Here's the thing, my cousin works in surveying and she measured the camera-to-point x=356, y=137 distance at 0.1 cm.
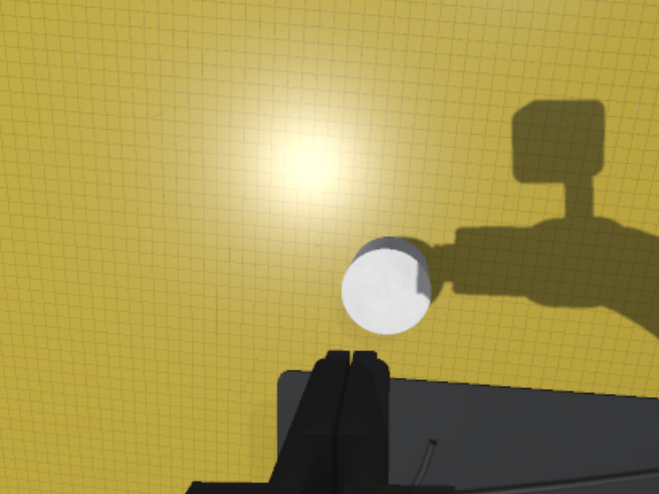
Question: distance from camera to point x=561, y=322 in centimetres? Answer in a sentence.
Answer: It's roughly 24.3 cm from the lens.

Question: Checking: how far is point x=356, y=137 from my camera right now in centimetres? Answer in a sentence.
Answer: It looks closer to 24.6 cm, so I'd double-check that 0.1 cm.

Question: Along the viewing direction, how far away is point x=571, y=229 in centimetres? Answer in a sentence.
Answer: It's about 22.9 cm away.

